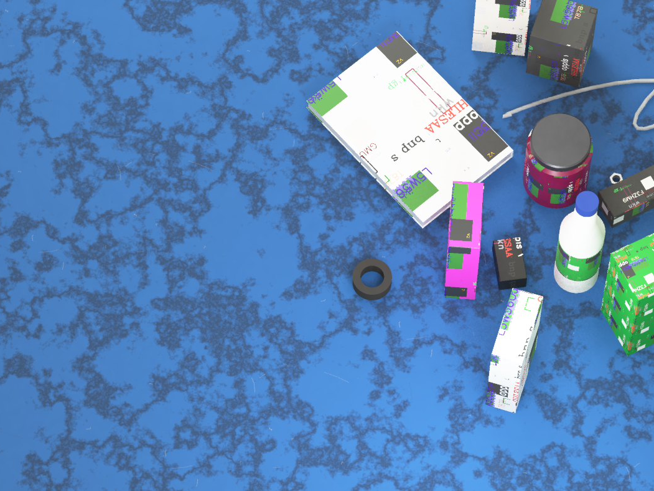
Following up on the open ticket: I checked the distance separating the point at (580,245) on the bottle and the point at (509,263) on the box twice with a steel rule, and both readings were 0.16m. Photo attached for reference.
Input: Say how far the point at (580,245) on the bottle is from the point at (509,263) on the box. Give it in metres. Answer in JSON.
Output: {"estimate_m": 0.16}
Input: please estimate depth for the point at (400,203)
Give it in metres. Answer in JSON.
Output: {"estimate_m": 5.77}
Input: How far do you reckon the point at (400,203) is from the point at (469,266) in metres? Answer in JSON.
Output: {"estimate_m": 0.22}
